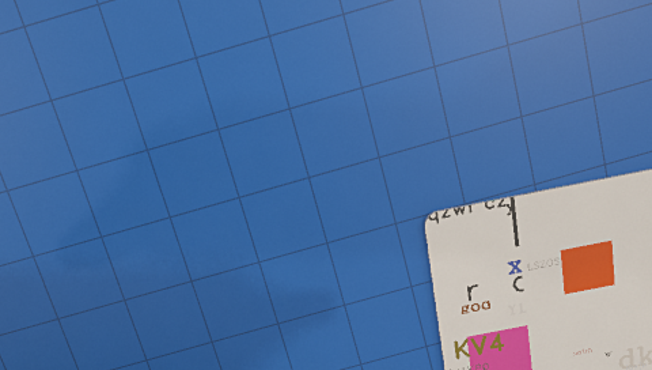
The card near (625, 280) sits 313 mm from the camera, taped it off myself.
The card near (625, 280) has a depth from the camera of 313 mm.
